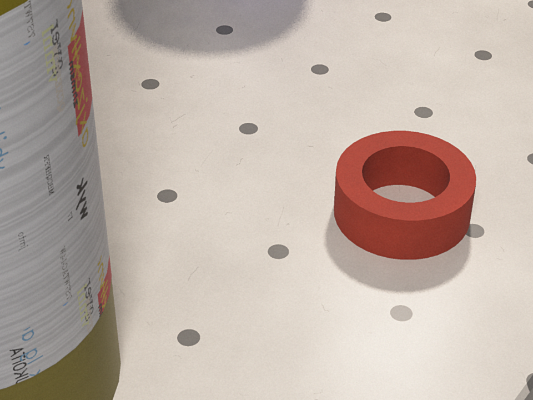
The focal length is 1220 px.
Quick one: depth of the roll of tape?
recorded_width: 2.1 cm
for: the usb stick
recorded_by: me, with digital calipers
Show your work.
True span ≈ 4.9 cm
Opposite edges: (335, 187), (472, 202)
Span in pixels = √((472 − 335)² + (202 − 187)²) = 138 px
Distance = focal length × true span / span in pixels = 1220 × 4.9 / 138 = 43.3 cm
